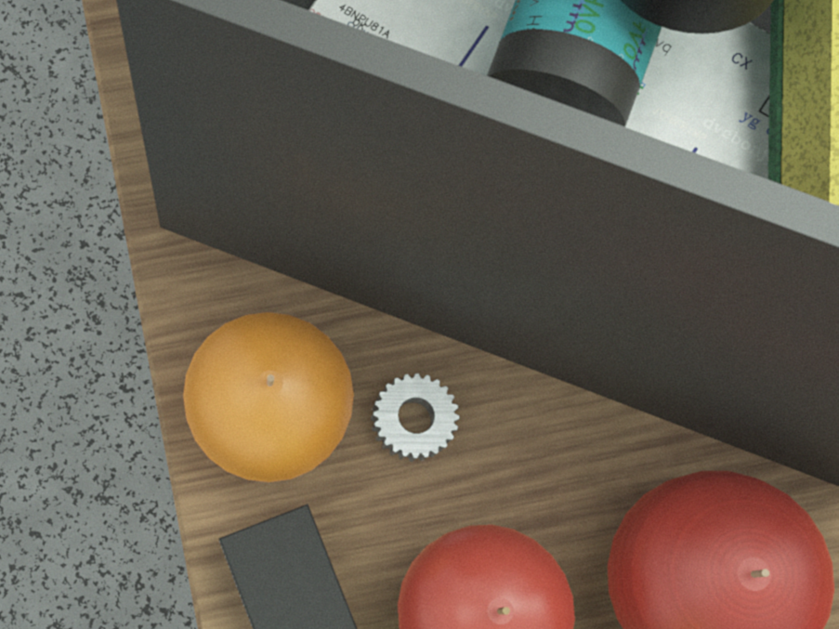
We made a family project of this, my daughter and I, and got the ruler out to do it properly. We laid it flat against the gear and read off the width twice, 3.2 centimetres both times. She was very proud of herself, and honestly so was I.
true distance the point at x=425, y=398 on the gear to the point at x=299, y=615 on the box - 9.9 centimetres
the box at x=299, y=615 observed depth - 51.6 centimetres
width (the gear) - 3.2 centimetres
